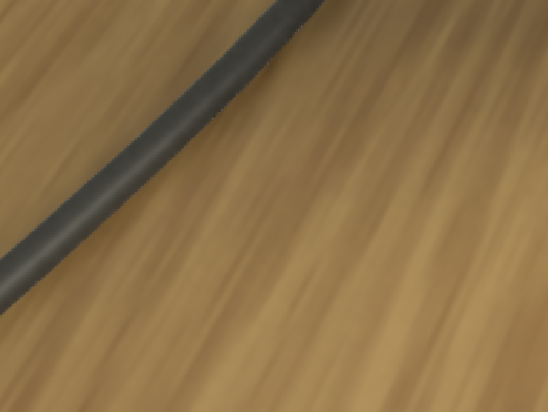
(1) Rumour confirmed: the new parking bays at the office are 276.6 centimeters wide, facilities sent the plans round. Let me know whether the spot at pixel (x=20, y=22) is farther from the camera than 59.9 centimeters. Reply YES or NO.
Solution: NO
